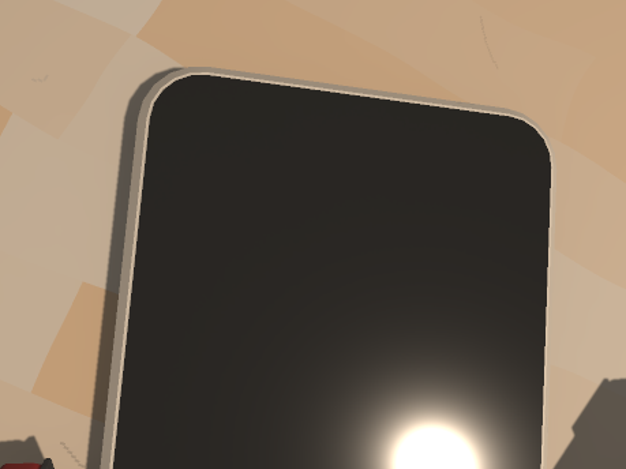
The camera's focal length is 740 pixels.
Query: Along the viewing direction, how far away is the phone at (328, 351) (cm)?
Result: 12.3 cm
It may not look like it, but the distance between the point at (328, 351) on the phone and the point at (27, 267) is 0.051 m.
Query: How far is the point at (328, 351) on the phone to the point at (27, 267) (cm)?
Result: 5.1 cm
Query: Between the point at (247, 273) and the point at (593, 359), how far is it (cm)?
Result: 6.9 cm
